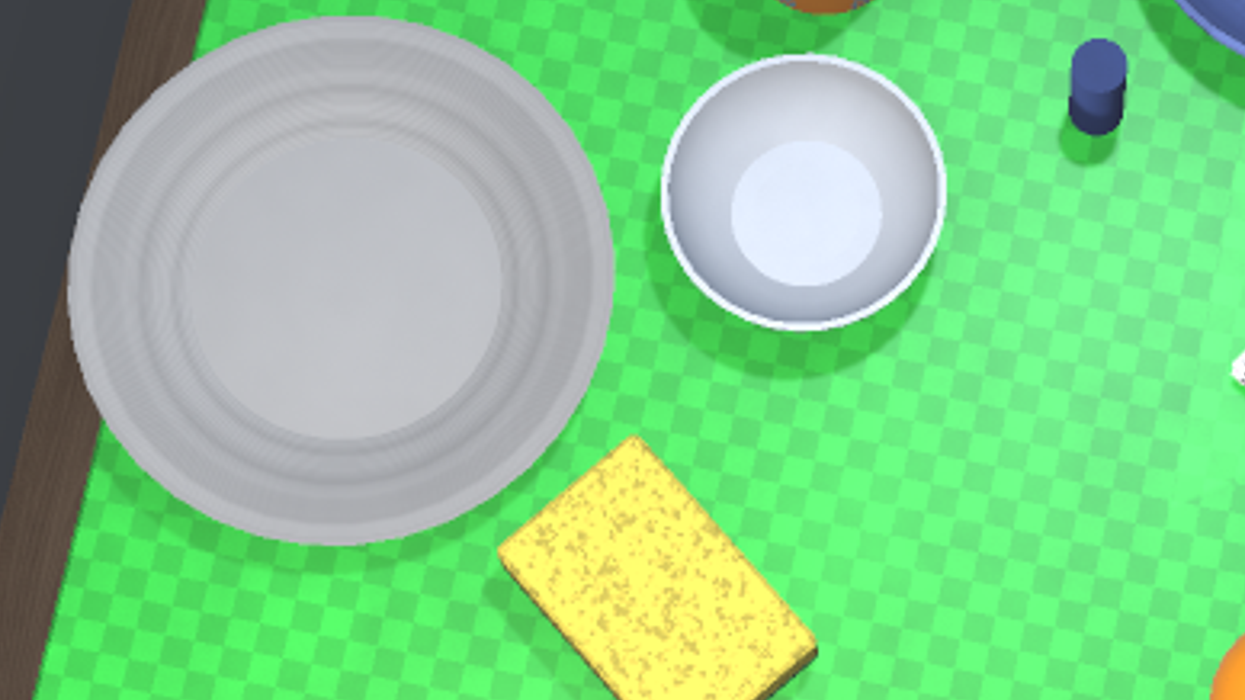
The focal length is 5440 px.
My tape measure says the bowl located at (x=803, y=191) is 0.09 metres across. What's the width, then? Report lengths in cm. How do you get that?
Real size: about 9.0 cm, as given
So the width is 9.0 cm.
